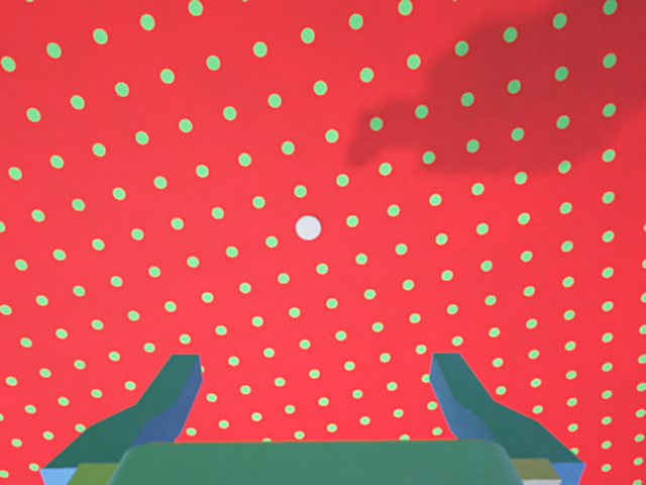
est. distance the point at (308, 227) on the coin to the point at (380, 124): 92 mm.
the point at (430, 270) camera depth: 289 mm.
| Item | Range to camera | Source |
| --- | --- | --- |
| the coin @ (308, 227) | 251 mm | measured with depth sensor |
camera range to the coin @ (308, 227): 251 mm.
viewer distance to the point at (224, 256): 258 mm.
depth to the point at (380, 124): 231 mm.
